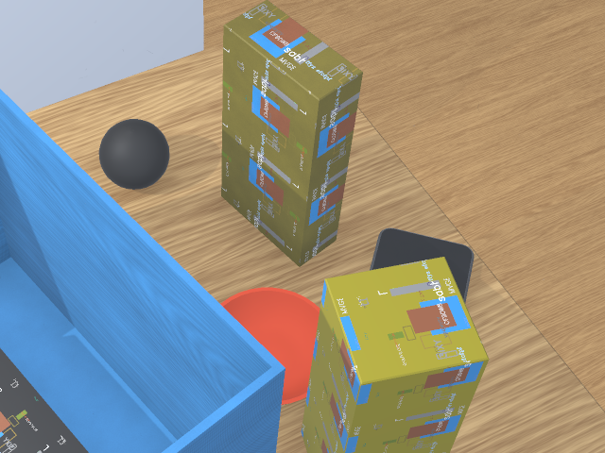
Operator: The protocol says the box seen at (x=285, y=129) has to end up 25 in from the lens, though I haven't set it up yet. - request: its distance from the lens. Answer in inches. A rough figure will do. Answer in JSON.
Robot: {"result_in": 29}
